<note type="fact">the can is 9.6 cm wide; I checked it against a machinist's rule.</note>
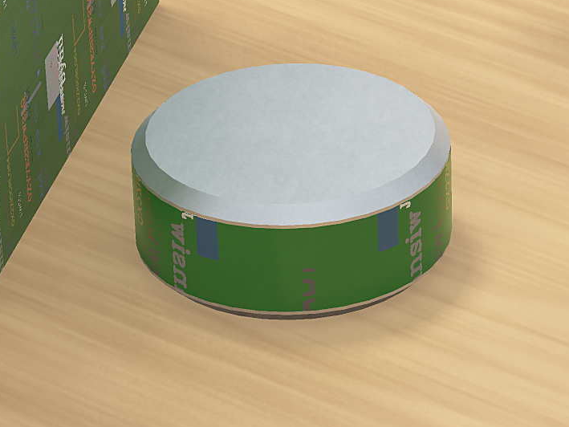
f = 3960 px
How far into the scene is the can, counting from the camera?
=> Roughly 117.2 cm
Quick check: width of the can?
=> 9.6 cm
